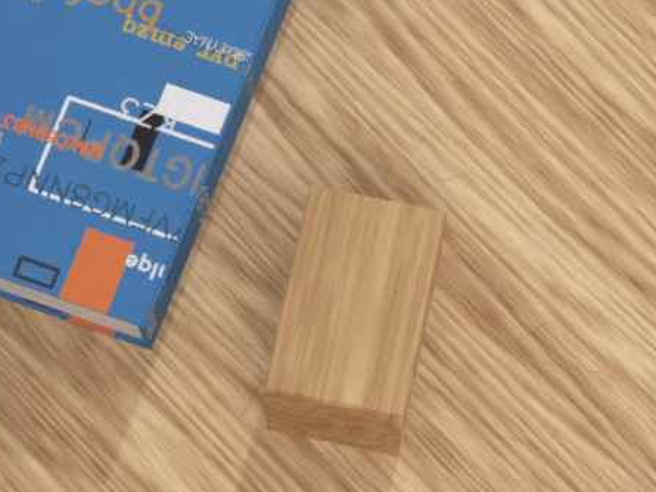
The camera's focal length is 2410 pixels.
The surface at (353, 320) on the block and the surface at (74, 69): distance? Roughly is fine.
12 cm
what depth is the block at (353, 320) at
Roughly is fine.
65 cm
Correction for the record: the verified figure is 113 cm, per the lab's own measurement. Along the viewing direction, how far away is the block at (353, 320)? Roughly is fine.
113 cm
